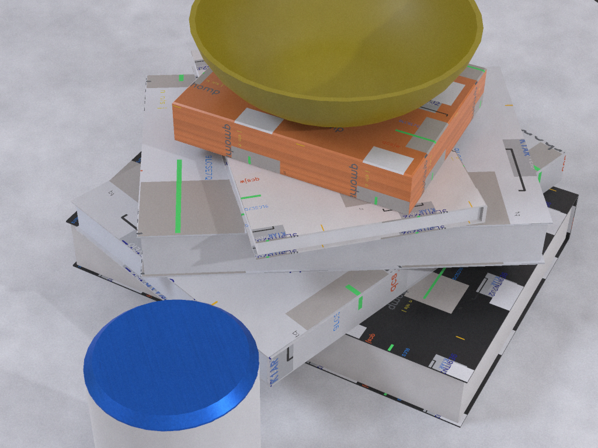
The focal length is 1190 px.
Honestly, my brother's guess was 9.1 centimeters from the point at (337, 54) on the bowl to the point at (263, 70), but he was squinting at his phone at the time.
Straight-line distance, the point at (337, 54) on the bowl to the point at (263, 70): 4.3 centimeters.
